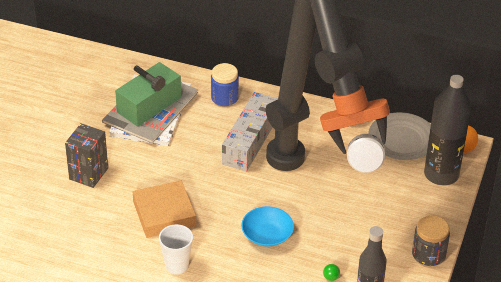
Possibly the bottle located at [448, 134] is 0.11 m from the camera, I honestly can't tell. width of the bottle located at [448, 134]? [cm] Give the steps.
Distance from the camera ≈ 319.0 cm
Edge pixels: (430, 126), (466, 133)
Size in pixels = √((466 - 430)² + (133 - 126)²) = 37 px
Focal length ≈ 1340 px
True size = distance from the camera × size in pixels / focal length = 319.0 × 37 / 1340 = 8.8 cm
